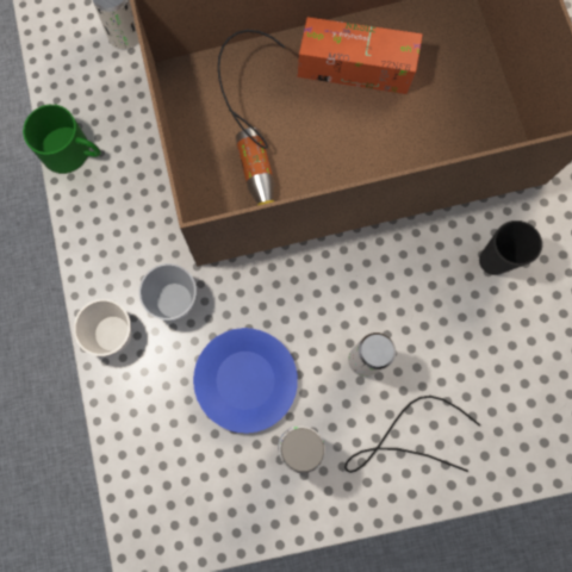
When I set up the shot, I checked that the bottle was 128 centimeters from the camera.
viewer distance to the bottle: 128 centimeters
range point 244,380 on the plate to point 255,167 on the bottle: 40.9 centimeters
